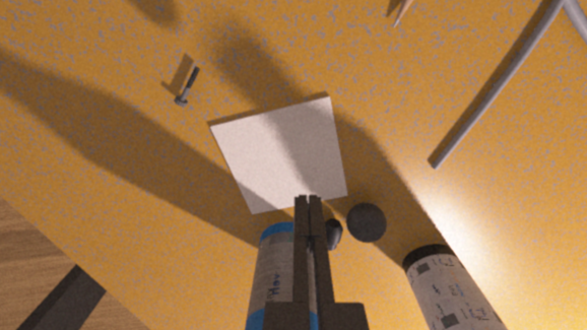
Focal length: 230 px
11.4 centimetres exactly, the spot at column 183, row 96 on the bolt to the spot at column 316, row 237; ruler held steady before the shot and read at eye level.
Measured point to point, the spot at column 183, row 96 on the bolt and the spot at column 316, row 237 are 11.4 centimetres apart.
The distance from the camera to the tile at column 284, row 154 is 16.5 centimetres.
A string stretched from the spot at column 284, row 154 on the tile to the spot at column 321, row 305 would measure 10.7 centimetres.
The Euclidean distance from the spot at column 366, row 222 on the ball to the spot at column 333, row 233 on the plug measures 3.1 centimetres.
